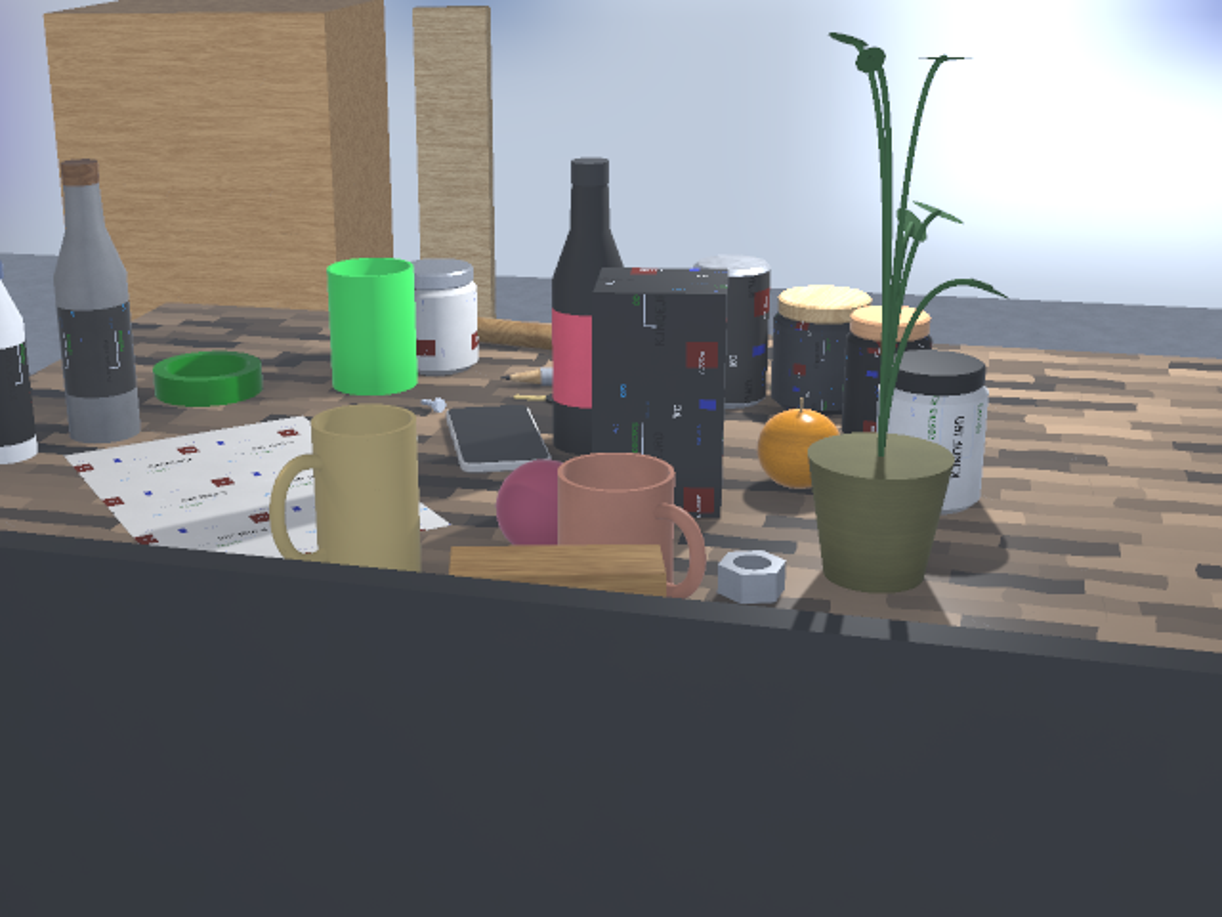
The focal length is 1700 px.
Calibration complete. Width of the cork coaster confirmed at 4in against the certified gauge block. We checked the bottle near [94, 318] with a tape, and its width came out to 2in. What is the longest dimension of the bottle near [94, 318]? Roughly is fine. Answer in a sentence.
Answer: It's 8in long.
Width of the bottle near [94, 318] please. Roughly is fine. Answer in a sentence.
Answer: You said it's 2in.
